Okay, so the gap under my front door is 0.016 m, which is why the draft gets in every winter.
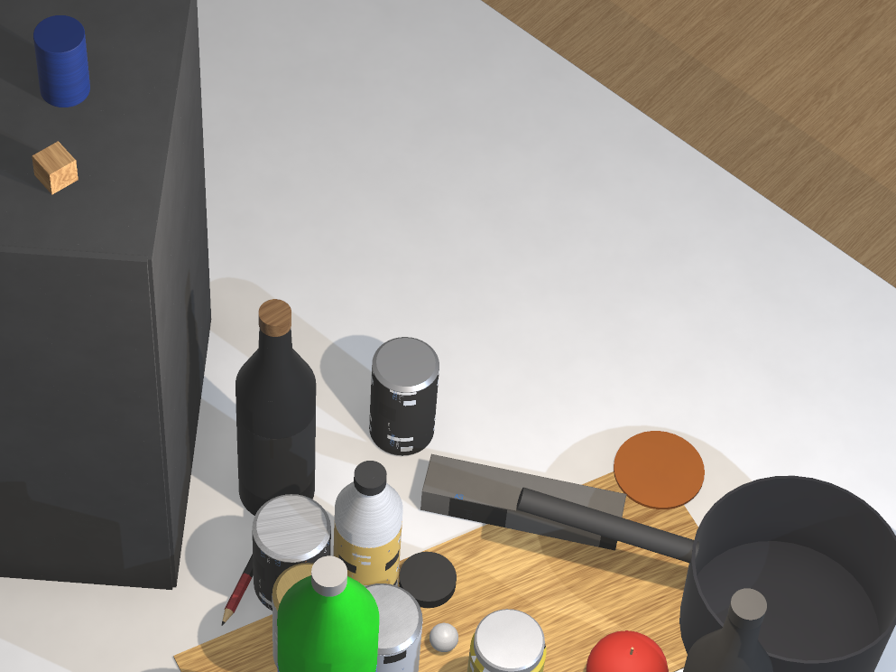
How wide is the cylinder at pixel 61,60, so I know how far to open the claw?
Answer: roughly 0.04 m
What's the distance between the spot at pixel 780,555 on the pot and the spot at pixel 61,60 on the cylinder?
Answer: roughly 0.89 m
